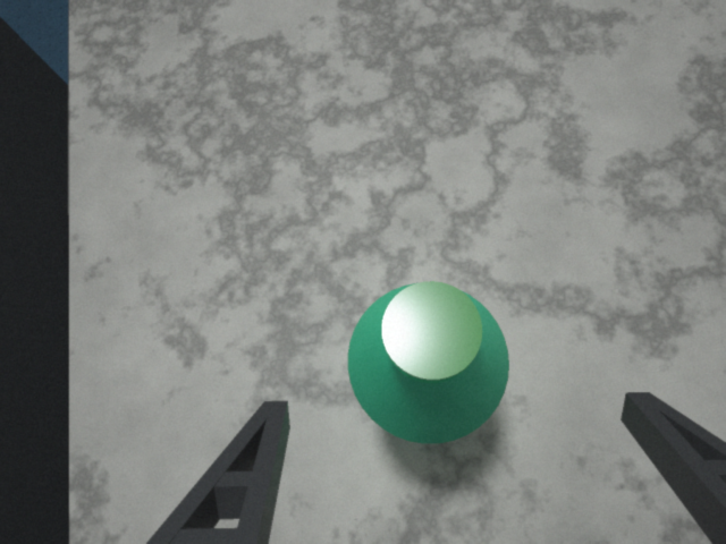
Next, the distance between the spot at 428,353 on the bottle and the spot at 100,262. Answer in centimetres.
My estimate is 35 centimetres.
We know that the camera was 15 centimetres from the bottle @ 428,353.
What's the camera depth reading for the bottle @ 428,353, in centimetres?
15 centimetres.
